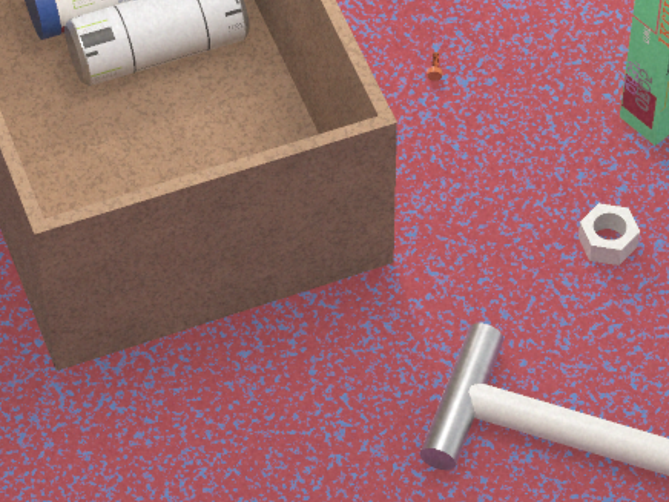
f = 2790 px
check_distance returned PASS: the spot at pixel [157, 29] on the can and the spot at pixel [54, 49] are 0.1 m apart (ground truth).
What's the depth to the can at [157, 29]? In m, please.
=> about 2.19 metres
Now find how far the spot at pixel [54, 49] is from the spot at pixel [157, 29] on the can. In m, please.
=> 0.1 metres
